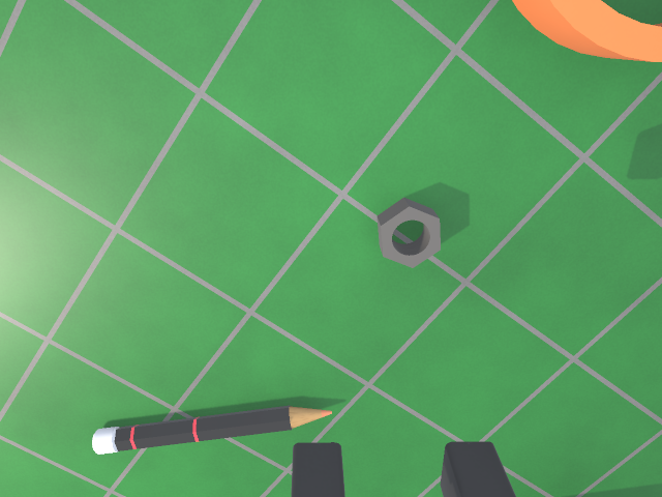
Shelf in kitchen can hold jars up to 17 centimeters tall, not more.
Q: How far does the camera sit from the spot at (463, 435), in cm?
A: Approximately 21.8 centimeters.
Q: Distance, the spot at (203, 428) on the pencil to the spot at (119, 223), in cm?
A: I get 8.8 centimeters.
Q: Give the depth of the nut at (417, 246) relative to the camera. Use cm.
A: Estimated at 17.8 centimeters.
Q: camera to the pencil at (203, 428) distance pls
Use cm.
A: I'd estimate 20.1 centimeters.
